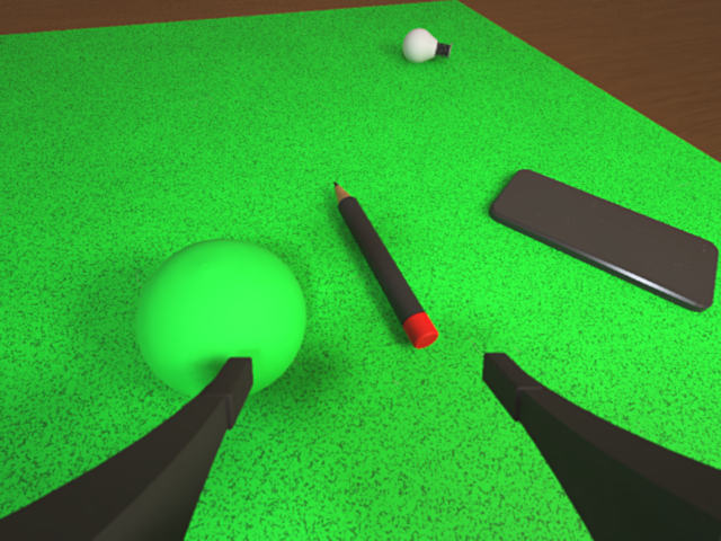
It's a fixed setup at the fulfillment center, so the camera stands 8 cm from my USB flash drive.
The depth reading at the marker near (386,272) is 23.1 cm.
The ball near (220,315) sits 14.5 cm from the camera.
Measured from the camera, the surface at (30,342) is 20.8 cm away.
